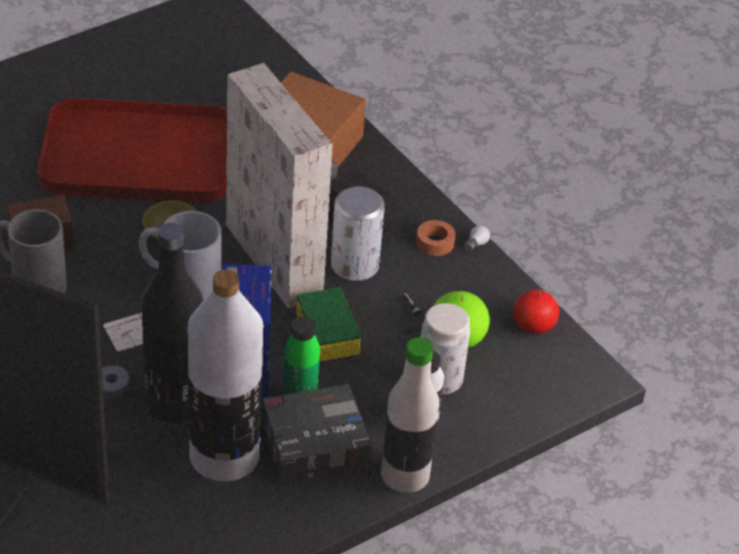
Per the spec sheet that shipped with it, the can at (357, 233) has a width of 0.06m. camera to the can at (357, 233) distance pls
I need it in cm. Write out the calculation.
Actual size: about 6.0 cm (your figure)
Edge pixels: (333, 232), (380, 235)
Size in pixels = sqrt((380 - 333)^2 + (235 - 232)^2) = 47 px
Focal length: about 1880 px
Distance = focal length * actual size / size in pixels = 1880 * 6.0 / 47 = 240.0 cm
